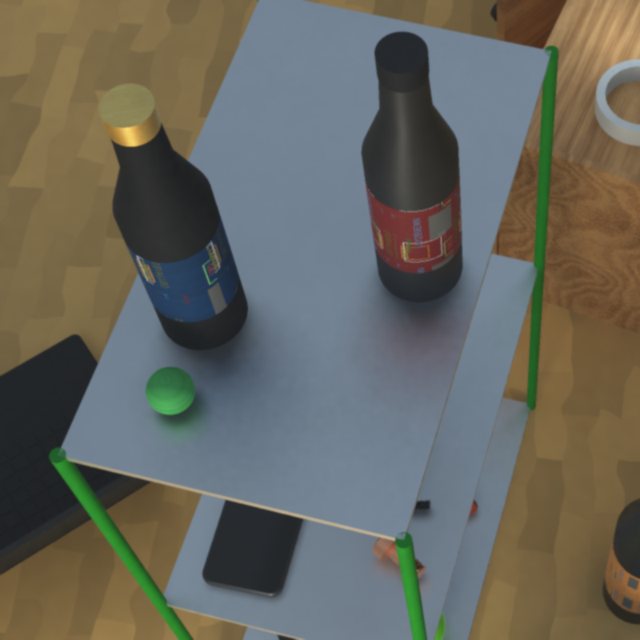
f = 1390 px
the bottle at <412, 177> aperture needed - 58 mm
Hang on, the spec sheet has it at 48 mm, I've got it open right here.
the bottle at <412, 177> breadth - 48 mm
